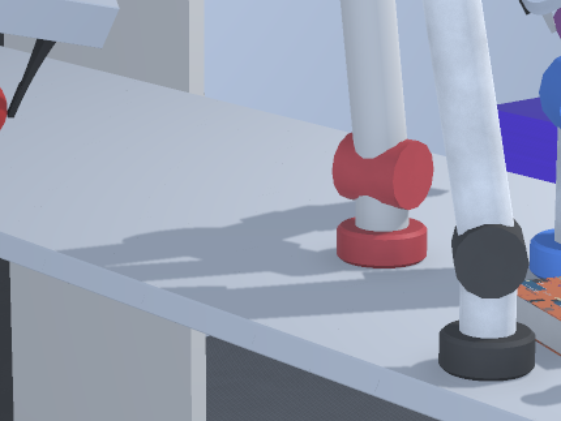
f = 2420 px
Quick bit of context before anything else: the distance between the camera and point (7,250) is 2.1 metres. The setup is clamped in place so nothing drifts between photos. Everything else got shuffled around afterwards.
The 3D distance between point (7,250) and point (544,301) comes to 0.5 metres.
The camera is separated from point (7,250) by 2.1 metres.
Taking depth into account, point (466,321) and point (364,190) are 0.3 metres apart.
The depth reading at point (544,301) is 1.8 metres.
